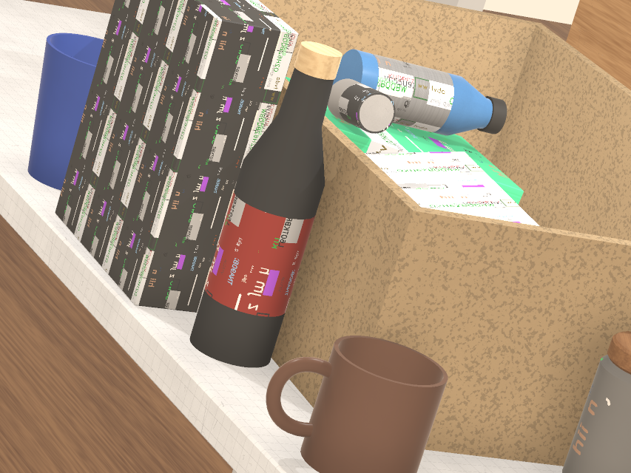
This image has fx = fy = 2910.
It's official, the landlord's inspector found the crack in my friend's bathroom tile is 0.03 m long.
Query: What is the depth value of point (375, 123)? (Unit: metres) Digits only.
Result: 2.29
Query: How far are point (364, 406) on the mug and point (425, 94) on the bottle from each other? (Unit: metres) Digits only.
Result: 0.55
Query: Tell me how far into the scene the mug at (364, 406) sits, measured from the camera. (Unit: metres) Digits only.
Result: 1.89
